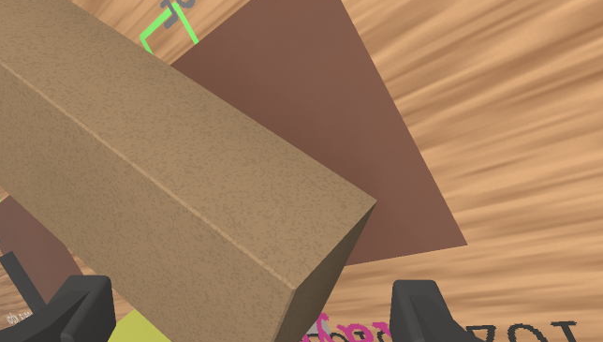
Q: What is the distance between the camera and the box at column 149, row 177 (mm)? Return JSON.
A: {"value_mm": 161}
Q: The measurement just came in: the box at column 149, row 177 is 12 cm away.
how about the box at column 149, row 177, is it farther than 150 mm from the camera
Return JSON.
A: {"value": false}
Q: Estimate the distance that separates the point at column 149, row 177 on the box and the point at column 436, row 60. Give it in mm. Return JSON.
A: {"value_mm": 73}
